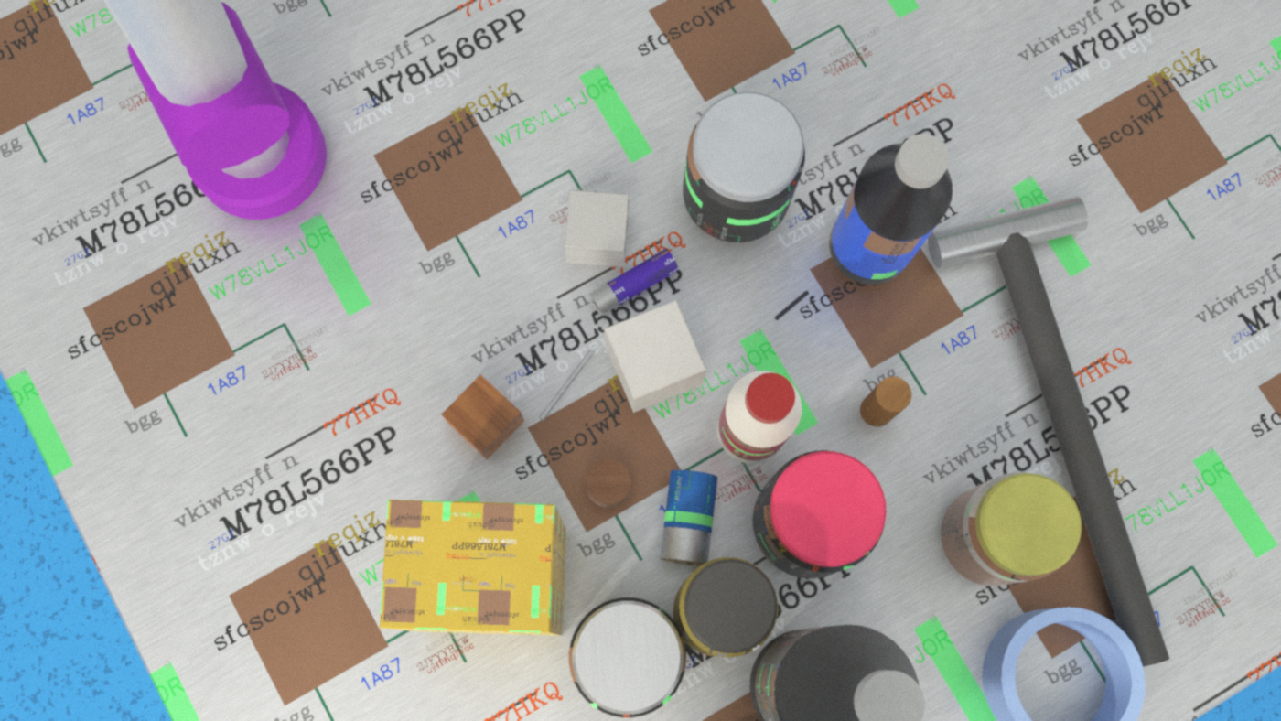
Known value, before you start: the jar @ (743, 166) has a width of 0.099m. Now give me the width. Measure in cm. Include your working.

Real size ≈ 9.9 cm (as stated)
Answer: 9.9 cm
